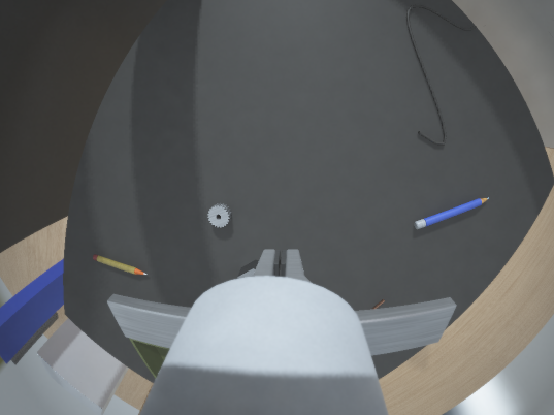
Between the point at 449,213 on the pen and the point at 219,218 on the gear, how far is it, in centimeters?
Around 26.9 cm, point to point.
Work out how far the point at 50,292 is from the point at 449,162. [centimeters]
Around 168.1 cm.
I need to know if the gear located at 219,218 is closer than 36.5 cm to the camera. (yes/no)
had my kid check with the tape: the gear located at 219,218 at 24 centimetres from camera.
yes
